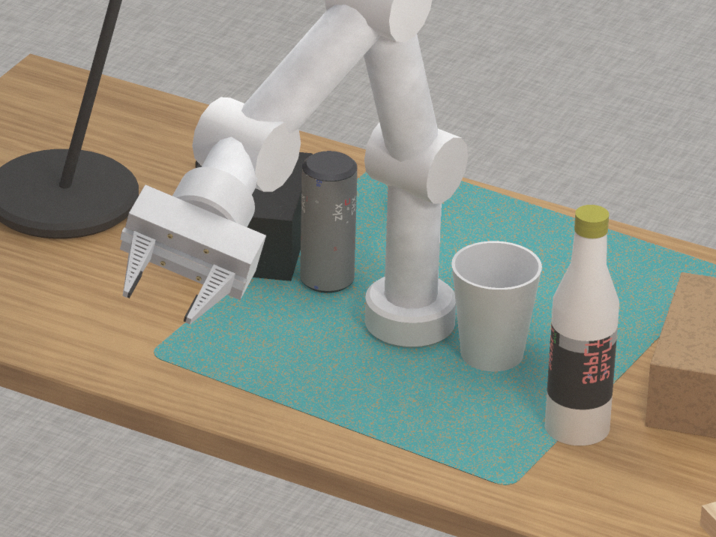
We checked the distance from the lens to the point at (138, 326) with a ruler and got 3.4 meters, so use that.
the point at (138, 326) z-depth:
3.4 meters.
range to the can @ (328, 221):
3.41 meters.
